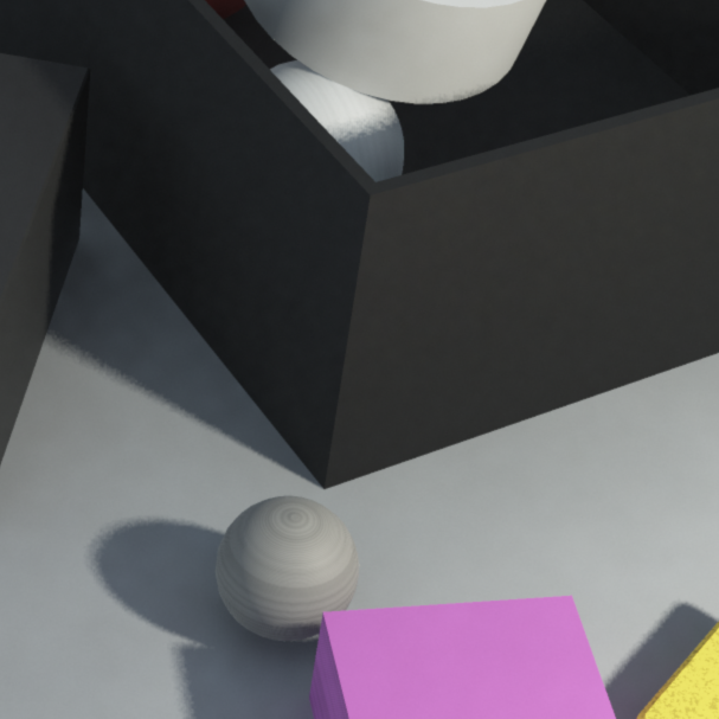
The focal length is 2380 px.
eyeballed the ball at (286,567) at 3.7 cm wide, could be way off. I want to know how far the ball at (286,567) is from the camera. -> Around 69 cm
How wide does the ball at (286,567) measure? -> Around 4.2 cm
